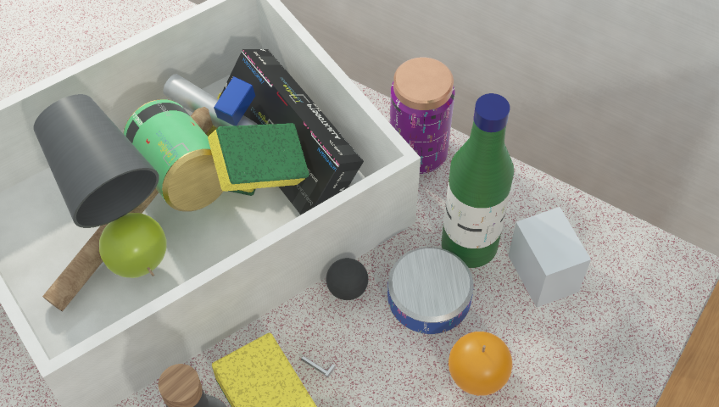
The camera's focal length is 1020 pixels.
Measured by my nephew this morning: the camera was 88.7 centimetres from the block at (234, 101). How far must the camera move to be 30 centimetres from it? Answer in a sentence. It works out to 58.7 centimetres.
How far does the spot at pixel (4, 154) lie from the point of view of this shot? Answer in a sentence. It's 89.6 centimetres away.
